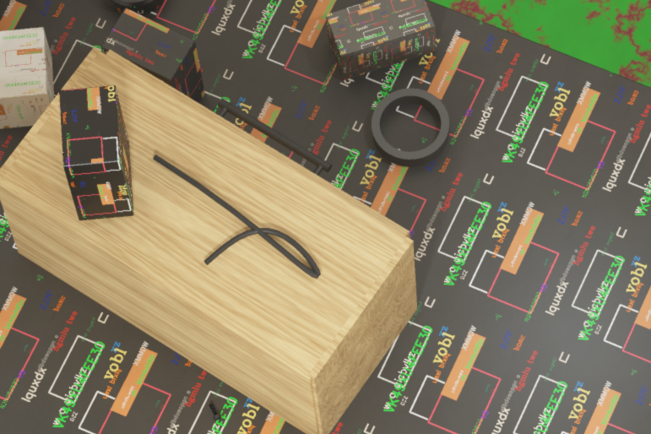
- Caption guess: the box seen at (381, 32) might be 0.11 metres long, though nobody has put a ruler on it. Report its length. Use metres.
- 0.13 metres
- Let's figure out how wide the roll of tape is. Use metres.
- 0.09 metres
